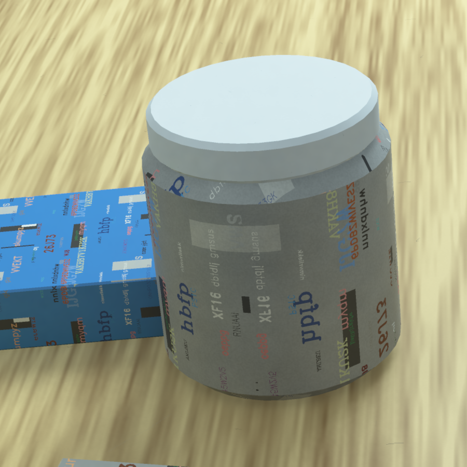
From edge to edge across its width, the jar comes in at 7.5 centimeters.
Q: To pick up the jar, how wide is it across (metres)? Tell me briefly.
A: Width-wise, the jar comes in at 0.075 meters.
